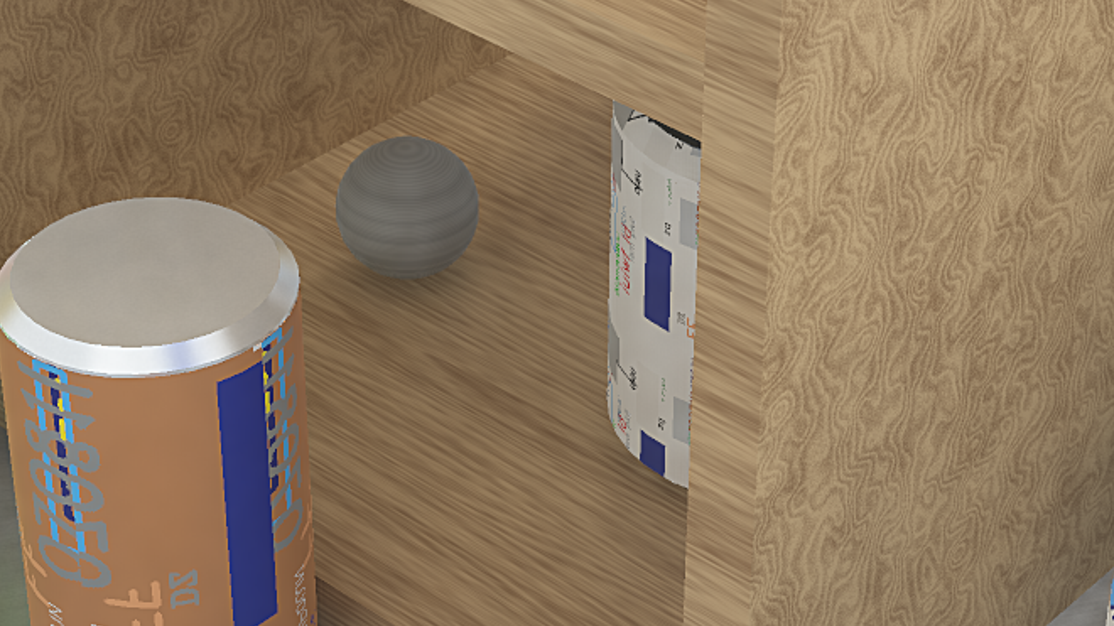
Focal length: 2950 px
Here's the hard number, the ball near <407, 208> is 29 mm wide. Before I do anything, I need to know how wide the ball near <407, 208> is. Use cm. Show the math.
Real span ~ 2.9 cm (as stated)
So the width is 2.9 cm.
